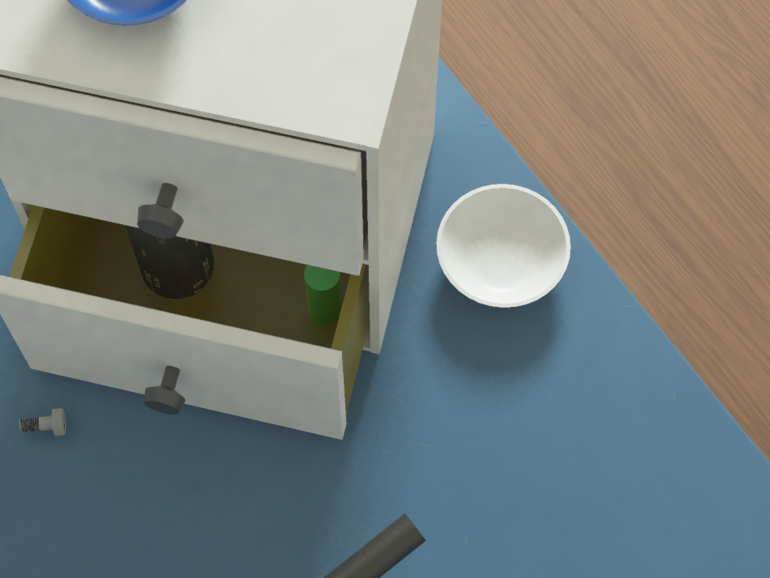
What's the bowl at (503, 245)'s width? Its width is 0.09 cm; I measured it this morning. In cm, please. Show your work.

0.09 cm can't be right, so I'll go by the picture.
Distance: about 128.1 cm
Endpoints: (457, 199), (549, 291)
Span in the image = sqrt((549 - 457)^2 + (291 - 199)^2) = 130 px
Focal length: about 1790 px
Real span = distance * span in the image / focal length = 128.1 * 130 / 1790 = 9.3 cm
